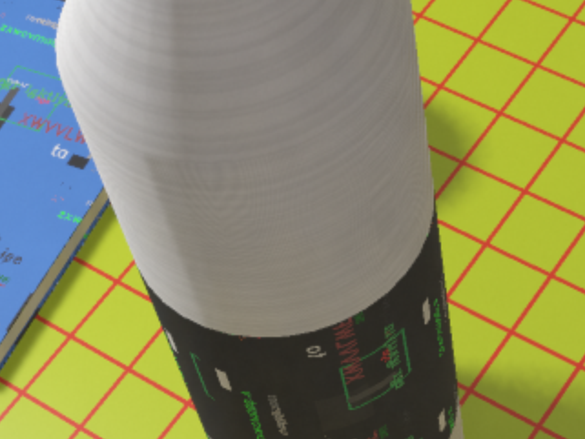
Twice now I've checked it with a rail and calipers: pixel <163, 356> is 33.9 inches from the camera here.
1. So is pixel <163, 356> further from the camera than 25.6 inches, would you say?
yes
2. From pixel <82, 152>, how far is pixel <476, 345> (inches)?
I get 10.2 inches.
